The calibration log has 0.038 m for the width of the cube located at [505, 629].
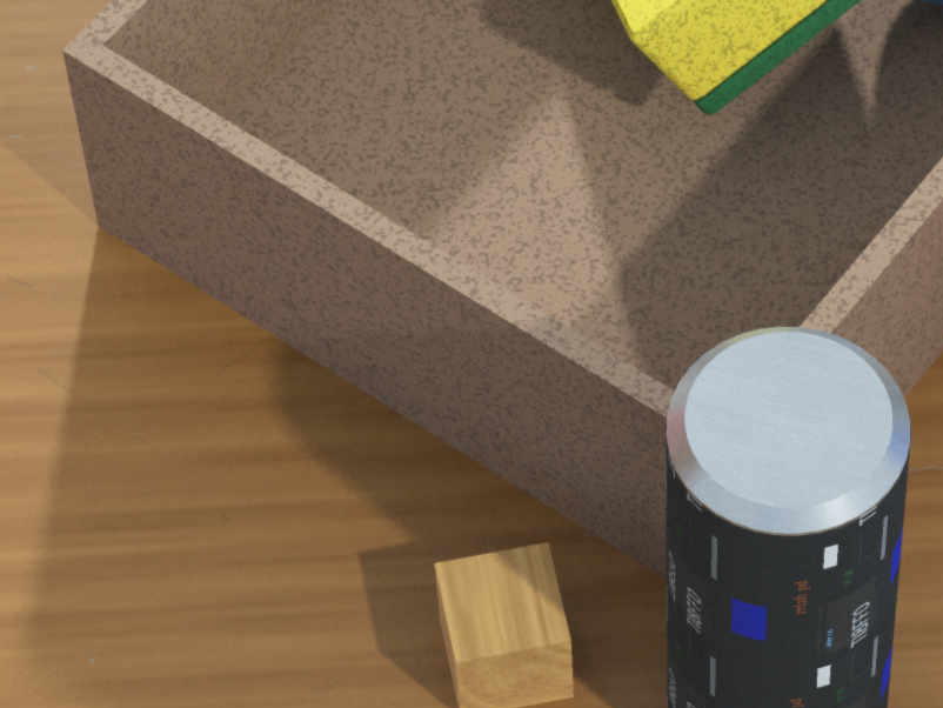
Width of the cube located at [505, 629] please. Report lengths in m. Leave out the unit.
0.038

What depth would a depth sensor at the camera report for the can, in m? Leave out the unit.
1.192

